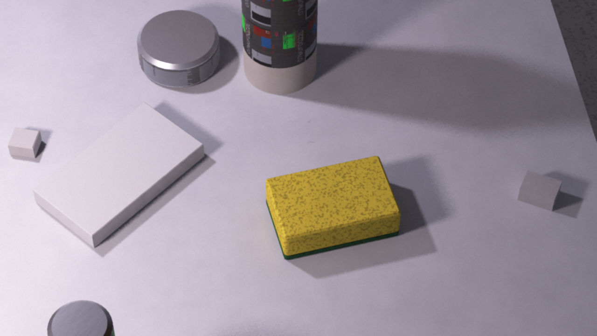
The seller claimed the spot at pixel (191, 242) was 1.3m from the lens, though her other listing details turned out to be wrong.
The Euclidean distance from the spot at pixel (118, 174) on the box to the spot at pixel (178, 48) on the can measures 0.16m.
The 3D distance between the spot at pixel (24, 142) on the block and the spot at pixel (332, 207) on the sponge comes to 0.32m.
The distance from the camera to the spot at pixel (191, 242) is 1.41m.
